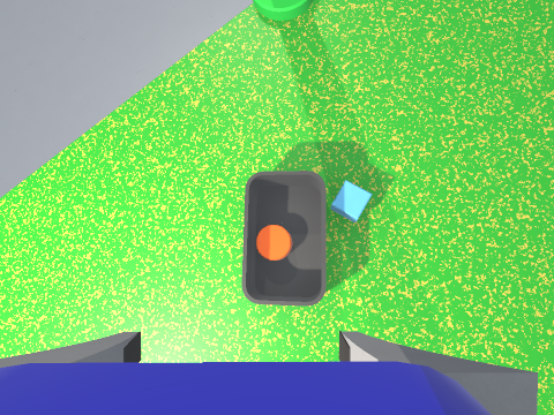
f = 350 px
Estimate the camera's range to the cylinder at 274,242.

The camera is 15.9 inches from the cylinder at 274,242.

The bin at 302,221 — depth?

I'd say 16.9 inches.

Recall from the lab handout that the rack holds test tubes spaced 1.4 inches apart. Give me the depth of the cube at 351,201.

About 15.6 inches from the camera.

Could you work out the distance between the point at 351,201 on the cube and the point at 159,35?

Somewhere around 46.4 inches.

